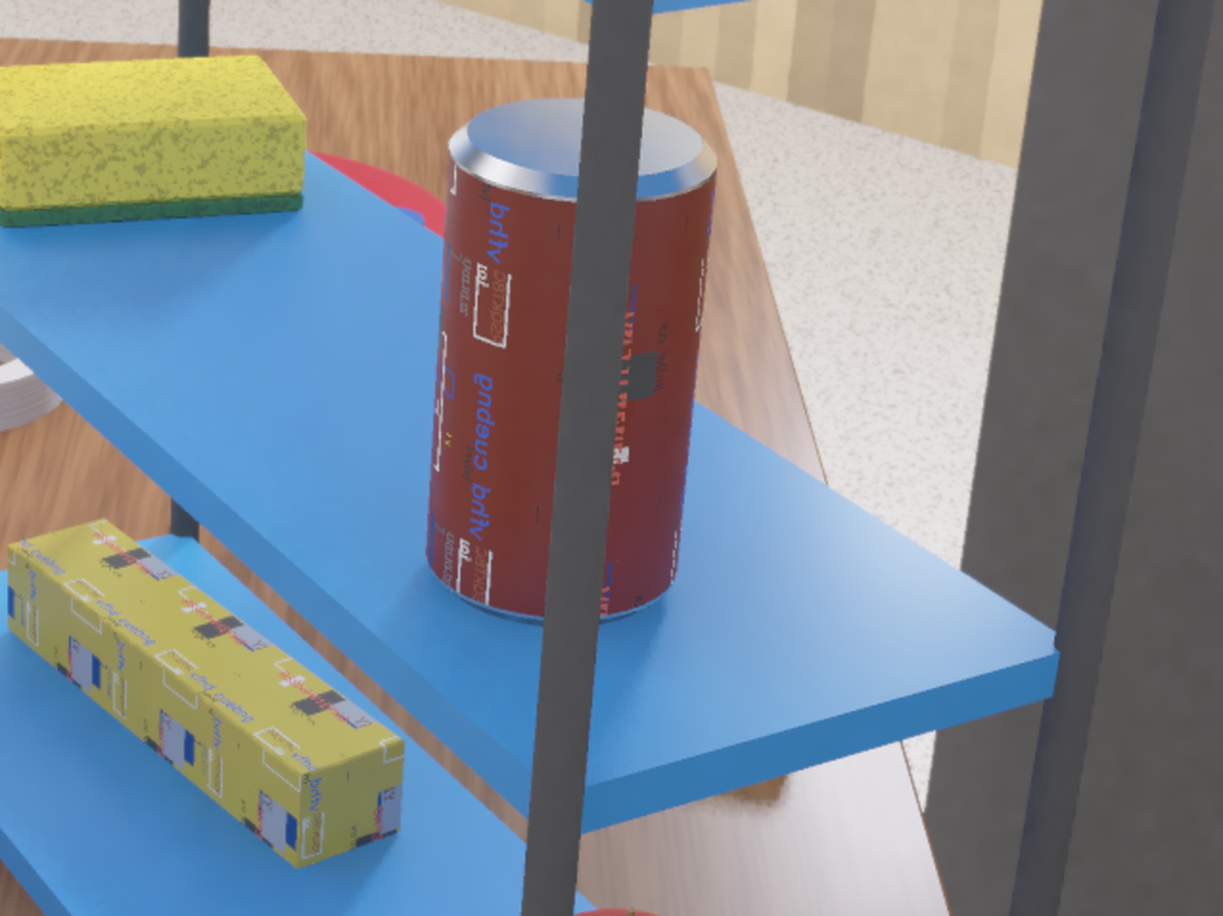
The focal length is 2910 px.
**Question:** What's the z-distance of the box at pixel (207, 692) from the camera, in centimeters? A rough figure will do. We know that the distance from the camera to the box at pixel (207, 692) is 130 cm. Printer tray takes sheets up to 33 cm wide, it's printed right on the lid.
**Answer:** 130 cm

